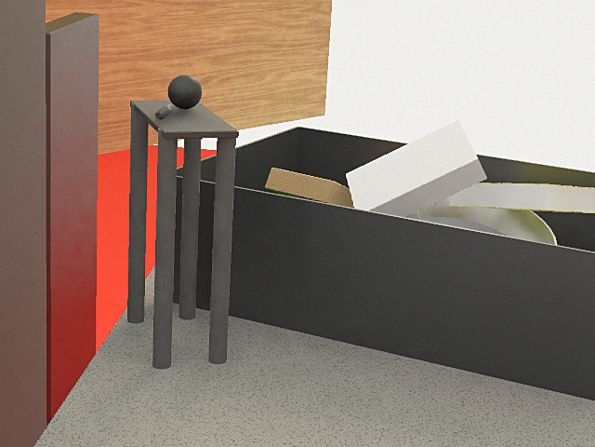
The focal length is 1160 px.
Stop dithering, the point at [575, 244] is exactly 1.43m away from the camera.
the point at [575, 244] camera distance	1.43m.
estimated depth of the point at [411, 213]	1.25m.
